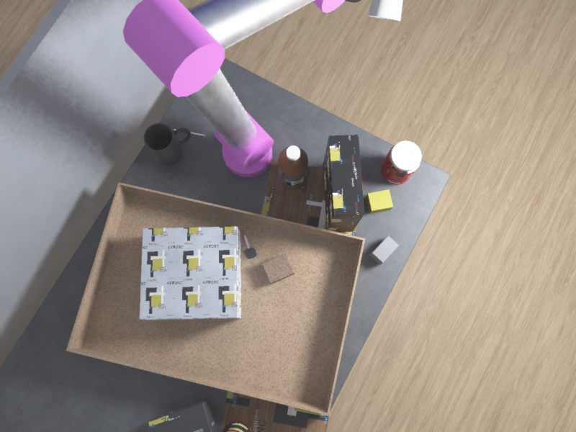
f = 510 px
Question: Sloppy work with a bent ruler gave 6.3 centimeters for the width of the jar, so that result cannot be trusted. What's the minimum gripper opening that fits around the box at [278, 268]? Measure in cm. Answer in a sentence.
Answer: The width of the box at [278, 268] is 6 centimeters.

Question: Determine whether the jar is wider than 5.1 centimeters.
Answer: Yes.

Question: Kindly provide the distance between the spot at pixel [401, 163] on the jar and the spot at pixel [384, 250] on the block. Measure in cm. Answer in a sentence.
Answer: The segment joining the spot at pixel [401, 163] on the jar and the spot at pixel [384, 250] on the block has a length of 21 centimeters.

